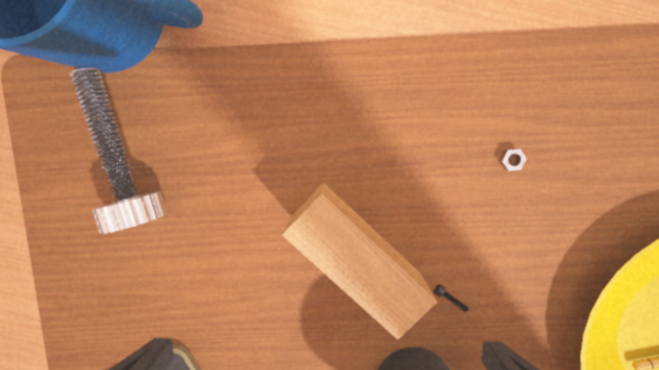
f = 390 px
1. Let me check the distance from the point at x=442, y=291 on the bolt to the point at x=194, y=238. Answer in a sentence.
The Euclidean distance from the point at x=442, y=291 on the bolt to the point at x=194, y=238 measures 16.6 cm.
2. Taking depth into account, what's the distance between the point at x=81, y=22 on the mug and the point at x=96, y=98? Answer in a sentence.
The straight-line distance between the point at x=81, y=22 on the mug and the point at x=96, y=98 is 5.8 cm.
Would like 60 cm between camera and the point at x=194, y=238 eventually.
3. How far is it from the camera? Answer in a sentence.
Along the camera's viewing axis, the point at x=194, y=238 is 25.8 cm out.
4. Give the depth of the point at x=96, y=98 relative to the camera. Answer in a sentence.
The z-distance from the camera to the point at x=96, y=98 is 22.3 cm.
